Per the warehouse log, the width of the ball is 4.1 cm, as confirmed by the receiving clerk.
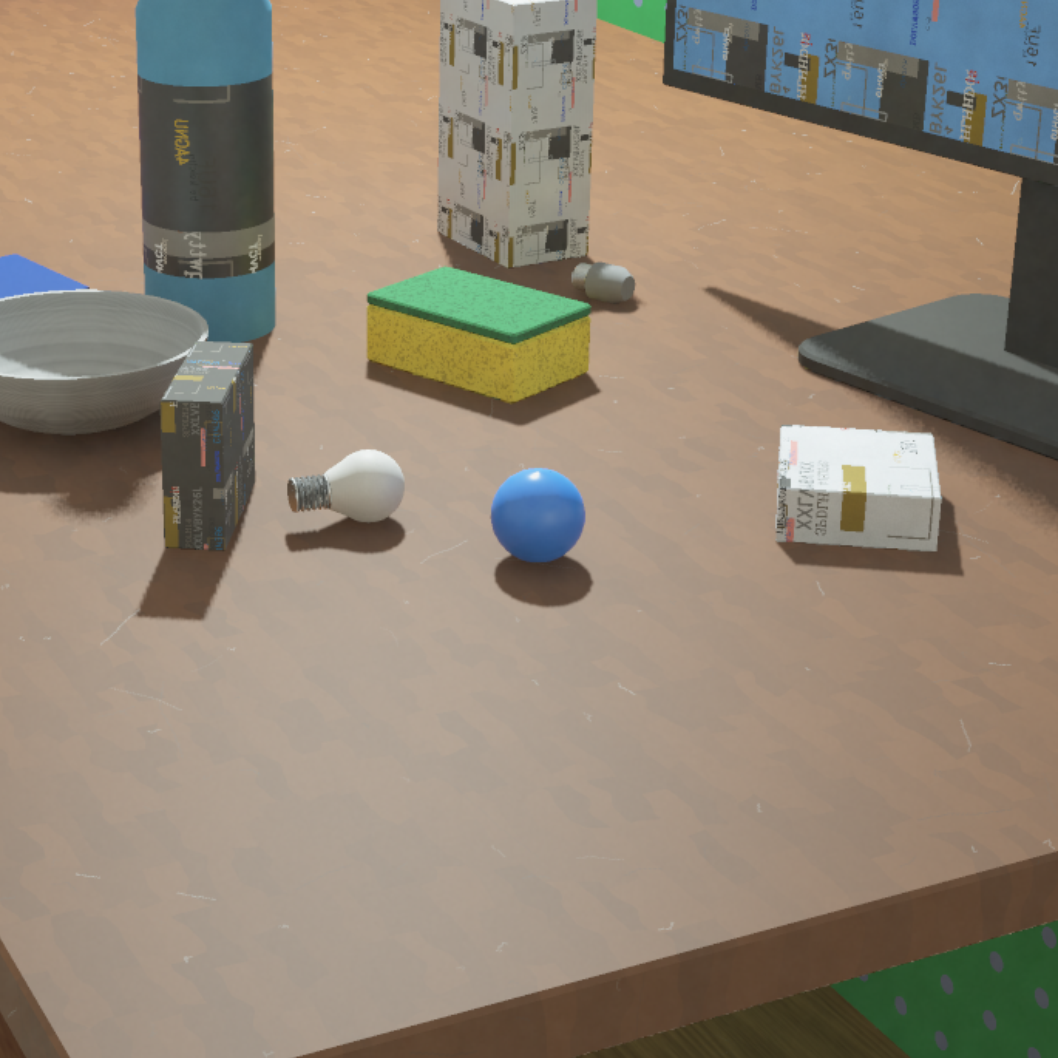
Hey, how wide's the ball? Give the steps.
Physical size = 4.1 cm (given)
Answer: 4.1 cm
